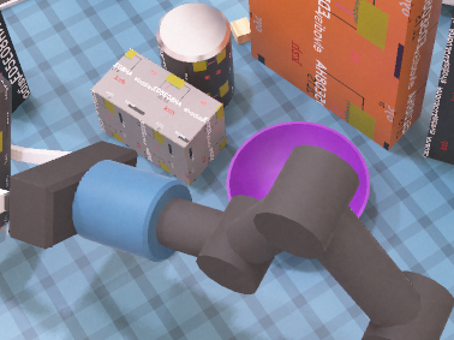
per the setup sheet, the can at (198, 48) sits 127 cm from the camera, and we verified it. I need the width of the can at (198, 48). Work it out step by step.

Distance ≈ 127.0 cm (given)
Edge pixels: (160, 58), (232, 53)
Span in pixels = sqrt((232 - 160)^2 + (58 - 53)^2) = 72 px
Focal length ≈ 1090 px
Physical span = distance * span in pixels / focal length = 127.0 * 72 / 1090 = 8.4 cm
